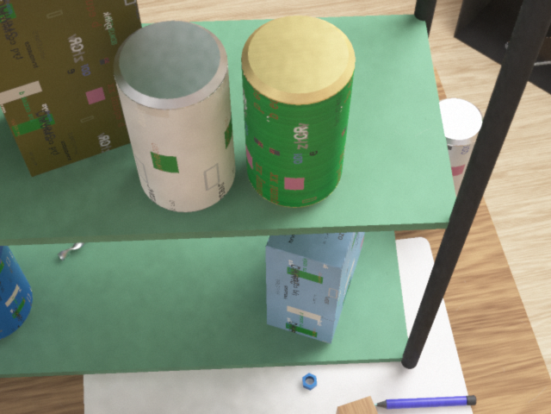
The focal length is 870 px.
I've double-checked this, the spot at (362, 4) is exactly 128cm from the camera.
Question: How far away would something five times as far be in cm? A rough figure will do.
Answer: Going by the figure you gave, it's 640cm.

